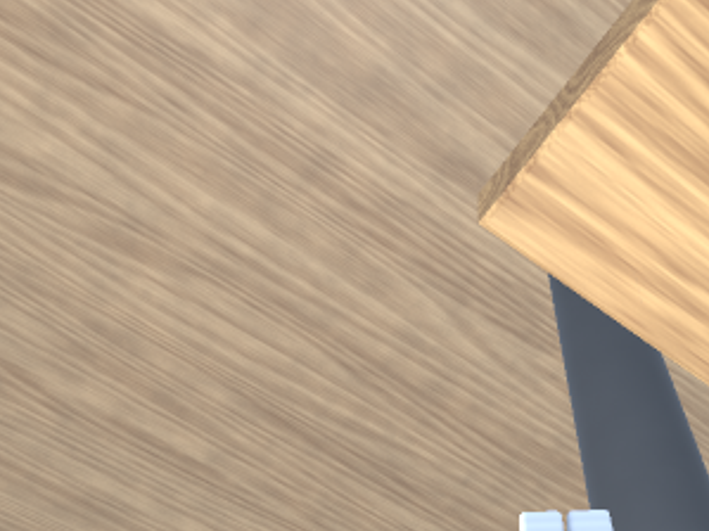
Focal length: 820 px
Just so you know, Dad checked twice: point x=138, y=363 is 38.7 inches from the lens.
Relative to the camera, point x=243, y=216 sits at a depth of 34.9 inches.
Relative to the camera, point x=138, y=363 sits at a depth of 38.7 inches.
